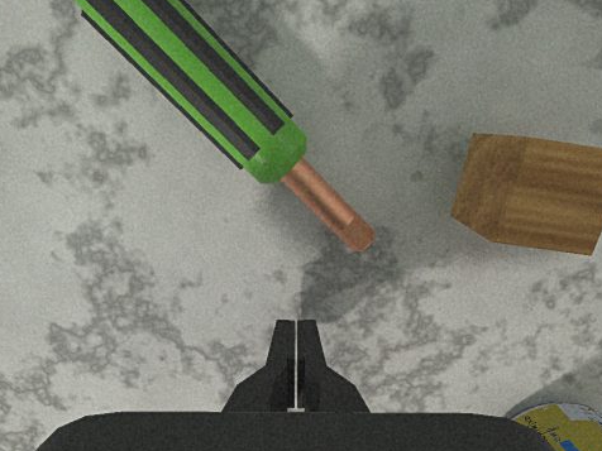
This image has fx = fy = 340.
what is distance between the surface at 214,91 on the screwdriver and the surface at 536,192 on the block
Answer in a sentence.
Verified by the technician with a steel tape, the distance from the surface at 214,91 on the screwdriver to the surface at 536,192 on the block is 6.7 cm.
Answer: Between the surface at 214,91 on the screwdriver and the surface at 536,192 on the block, the distance is 6.7 cm.
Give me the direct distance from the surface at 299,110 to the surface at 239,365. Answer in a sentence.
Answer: In the real scene, the surface at 299,110 and the surface at 239,365 are separated by 7.7 cm, point to point.
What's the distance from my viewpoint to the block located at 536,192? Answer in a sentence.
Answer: The distance from the camera to the block located at 536,192 is 6.9 cm.
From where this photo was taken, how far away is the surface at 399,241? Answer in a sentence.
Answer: Measured from the camera, the surface at 399,241 is 9.5 cm away.
